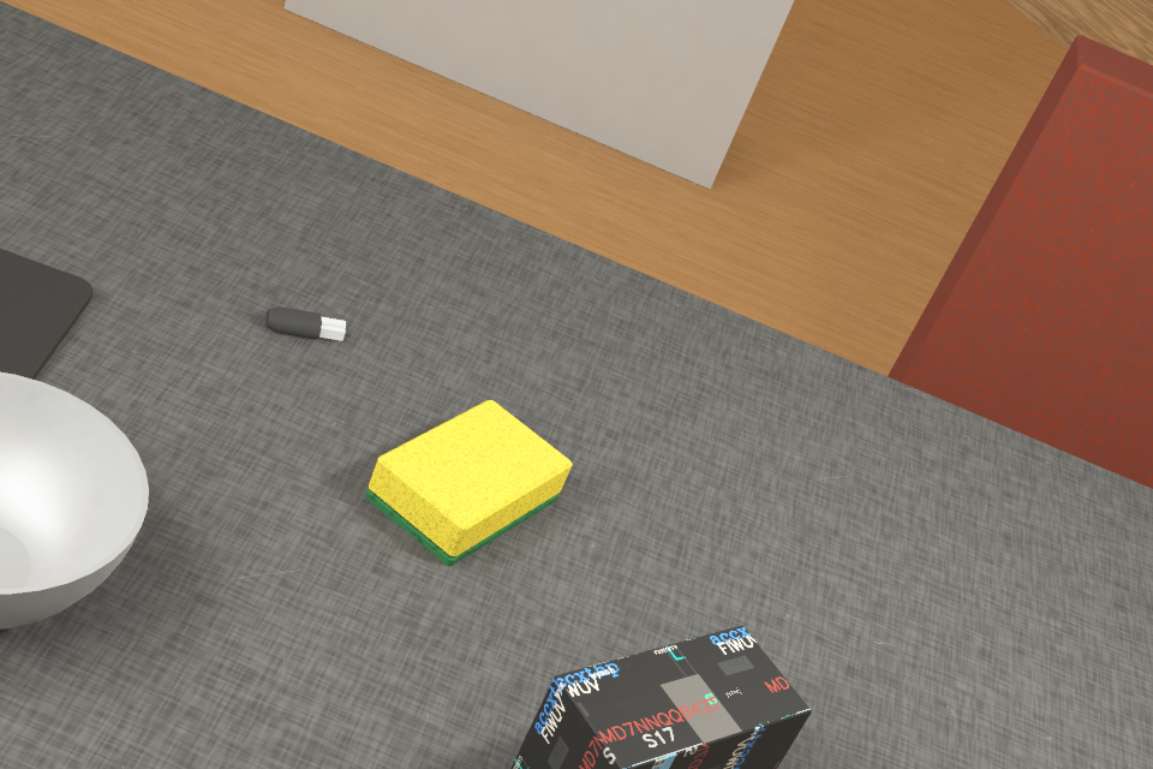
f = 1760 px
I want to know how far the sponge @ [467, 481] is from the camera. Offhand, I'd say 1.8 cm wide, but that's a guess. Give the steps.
True span ≈ 6.9 cm
Edges: (436, 428), (502, 534)
Span in the image = √((502 - 436)² + (534 - 428)²) = 125 px
Depth = focal length · true span / span in the image = 1760 · 6.9 / 125 = 97.2 cm
